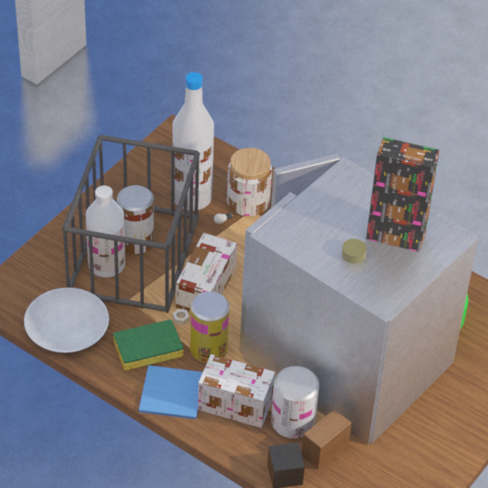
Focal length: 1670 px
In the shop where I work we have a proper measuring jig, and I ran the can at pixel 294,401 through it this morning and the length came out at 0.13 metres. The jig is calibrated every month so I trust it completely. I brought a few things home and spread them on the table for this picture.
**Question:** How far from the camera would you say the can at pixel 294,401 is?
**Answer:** Approx. 2.83 metres.

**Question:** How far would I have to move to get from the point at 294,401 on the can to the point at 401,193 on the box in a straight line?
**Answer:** Approx. 0.41 metres.

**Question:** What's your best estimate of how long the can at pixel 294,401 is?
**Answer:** 0.13 metres.

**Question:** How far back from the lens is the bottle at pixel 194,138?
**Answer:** Approx. 3.15 metres.

